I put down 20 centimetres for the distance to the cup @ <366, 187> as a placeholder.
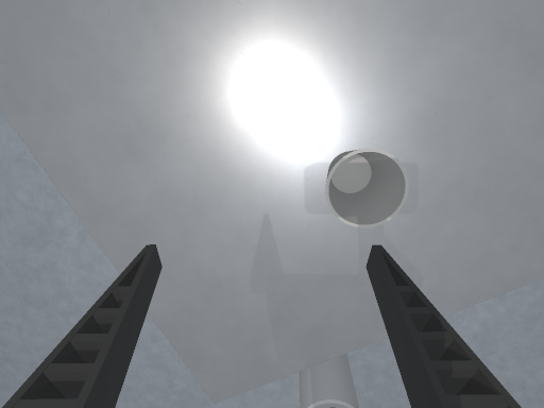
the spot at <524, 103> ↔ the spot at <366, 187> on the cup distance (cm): 18.6
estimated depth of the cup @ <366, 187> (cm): 35.6
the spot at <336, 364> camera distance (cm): 49.6
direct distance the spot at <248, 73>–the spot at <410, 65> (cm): 17.5
